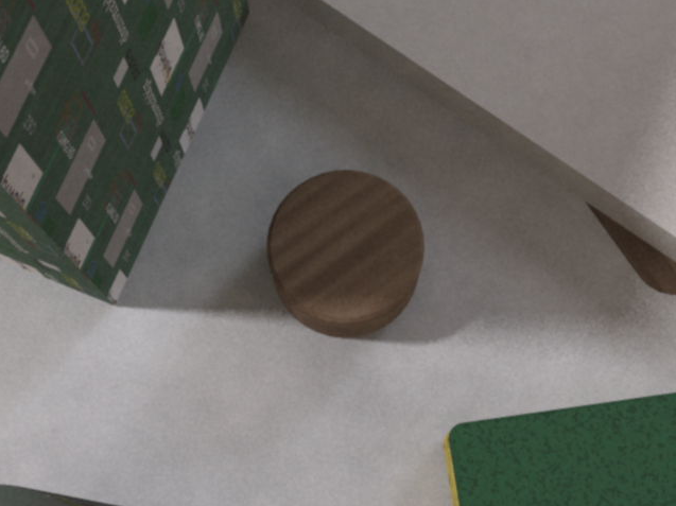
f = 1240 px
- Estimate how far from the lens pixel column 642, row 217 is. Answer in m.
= 0.327
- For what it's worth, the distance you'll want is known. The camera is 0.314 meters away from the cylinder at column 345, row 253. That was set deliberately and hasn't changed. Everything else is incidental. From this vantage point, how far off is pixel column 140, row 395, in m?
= 0.331
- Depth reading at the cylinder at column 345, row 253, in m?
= 0.314
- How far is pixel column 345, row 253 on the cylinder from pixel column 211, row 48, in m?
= 0.067
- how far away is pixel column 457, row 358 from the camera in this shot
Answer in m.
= 0.333
